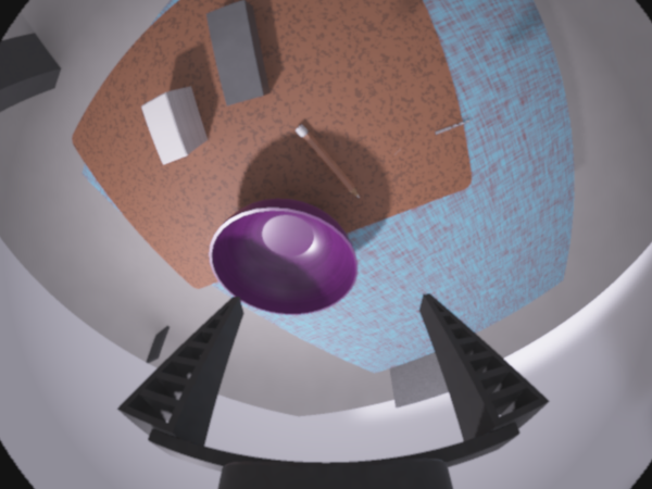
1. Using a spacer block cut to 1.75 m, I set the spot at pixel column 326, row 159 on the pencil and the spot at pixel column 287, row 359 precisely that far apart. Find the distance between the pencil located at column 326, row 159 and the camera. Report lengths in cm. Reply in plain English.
The camera sees the pencil located at column 326, row 159 at a depth of 20.2 cm.
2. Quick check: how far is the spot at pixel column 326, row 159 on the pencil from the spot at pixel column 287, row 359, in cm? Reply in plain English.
The distance from the spot at pixel column 326, row 159 on the pencil to the spot at pixel column 287, row 359 is 175 cm.
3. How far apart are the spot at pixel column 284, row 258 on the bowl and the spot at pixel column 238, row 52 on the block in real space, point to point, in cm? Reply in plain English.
The direct distance between the spot at pixel column 284, row 258 on the bowl and the spot at pixel column 238, row 52 on the block works out to 21.9 cm.
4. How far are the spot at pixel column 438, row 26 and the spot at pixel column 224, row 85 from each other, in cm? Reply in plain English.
In the real scene, the spot at pixel column 438, row 26 and the spot at pixel column 224, row 85 are separated by 18 cm, point to point.
